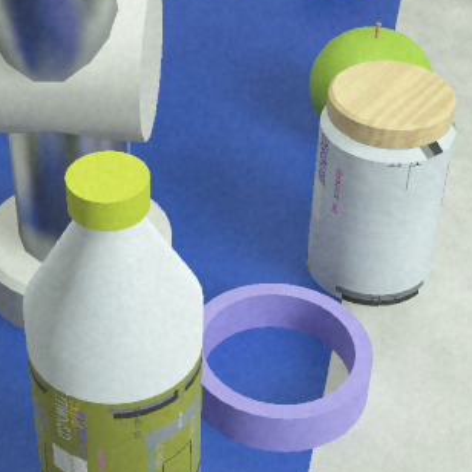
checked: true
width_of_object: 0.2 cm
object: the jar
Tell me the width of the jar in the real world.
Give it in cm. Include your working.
0.2 cm can't be right, so I'll go by the picture.
Distance ≈ 58.4 cm
Endpoints: (317, 171), (443, 194)
Span in the image = √((443 − 317)² + (194 − 171)²) = 128 px
Focal length ≈ 1130 px
Physical span = distance × span in the image ÷ focal length = 58.4 × 128 ÷ 1130 = 6.6 cm
